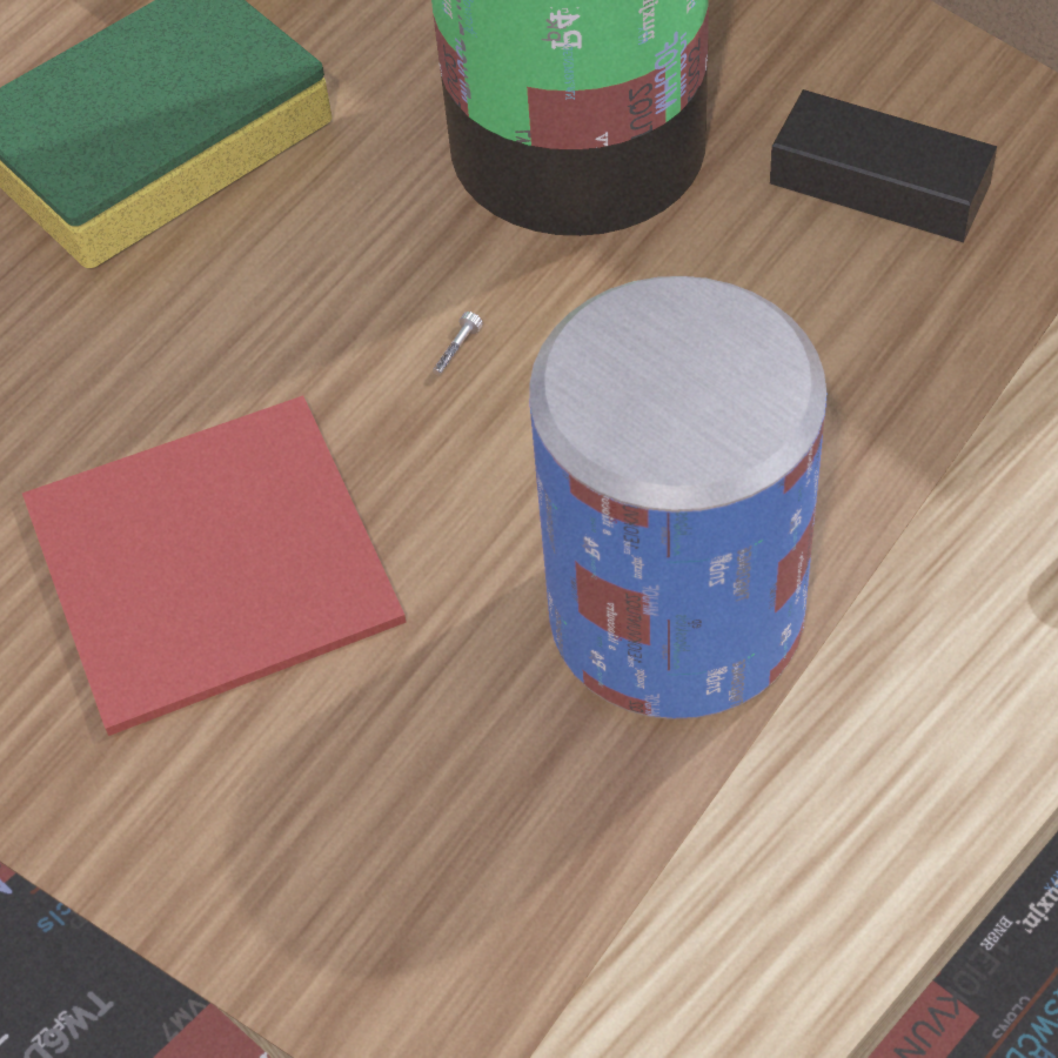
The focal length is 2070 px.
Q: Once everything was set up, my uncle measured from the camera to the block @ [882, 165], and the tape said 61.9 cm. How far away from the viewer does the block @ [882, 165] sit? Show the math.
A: Distance ≈ 61.9 cm, as given
No estimate is needed, so the answer is 61.9 cm.
